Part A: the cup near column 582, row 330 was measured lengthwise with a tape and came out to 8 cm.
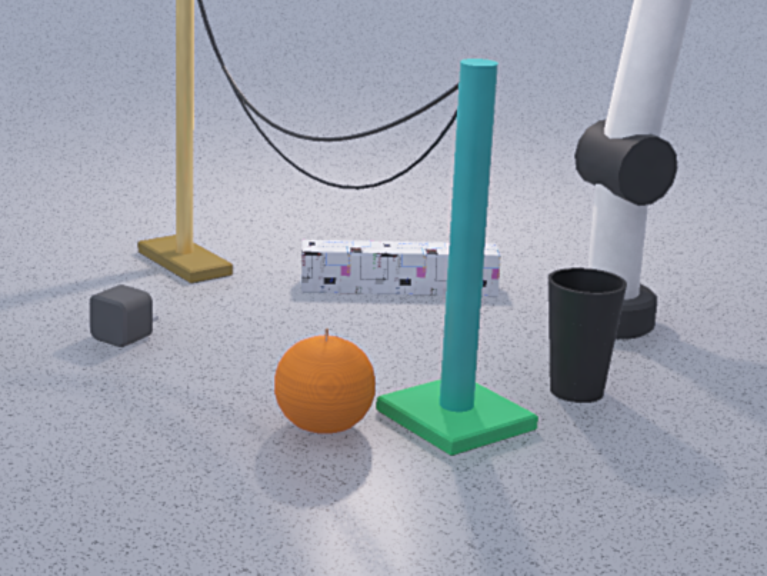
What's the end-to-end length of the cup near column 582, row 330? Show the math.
Physical size ≈ 8.0 cm (your figure)
So the length is 8.0 cm.
